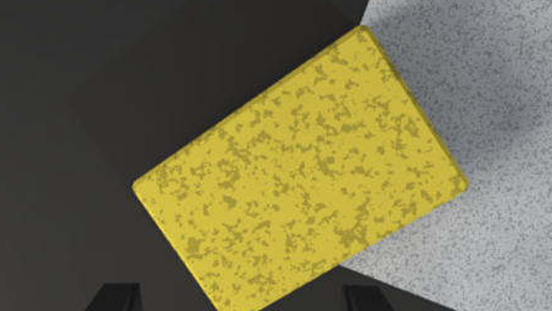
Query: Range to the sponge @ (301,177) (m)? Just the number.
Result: 0.208
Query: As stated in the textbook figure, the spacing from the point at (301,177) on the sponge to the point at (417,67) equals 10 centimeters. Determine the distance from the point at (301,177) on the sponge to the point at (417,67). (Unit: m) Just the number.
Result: 0.1
